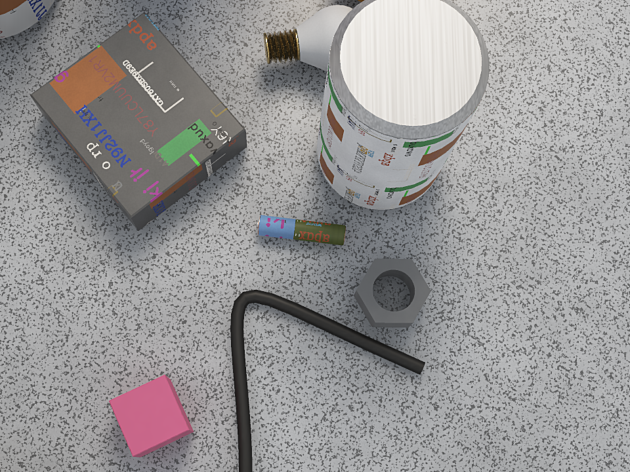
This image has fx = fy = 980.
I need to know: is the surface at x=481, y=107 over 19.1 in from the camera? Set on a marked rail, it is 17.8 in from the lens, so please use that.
no

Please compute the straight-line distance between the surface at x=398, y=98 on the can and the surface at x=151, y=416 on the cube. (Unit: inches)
6.3 in

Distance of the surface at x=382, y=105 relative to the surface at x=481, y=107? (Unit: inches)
5 in

